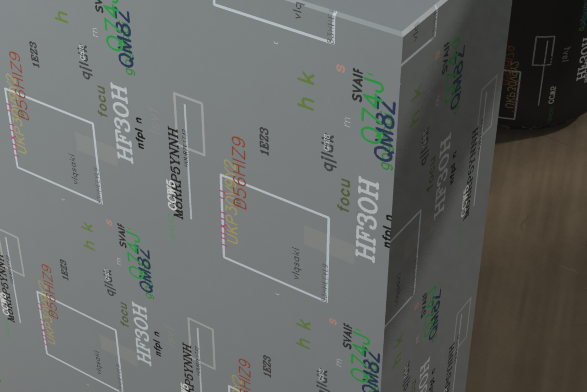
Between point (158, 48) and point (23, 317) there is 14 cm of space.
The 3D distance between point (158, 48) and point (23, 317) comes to 14 cm.
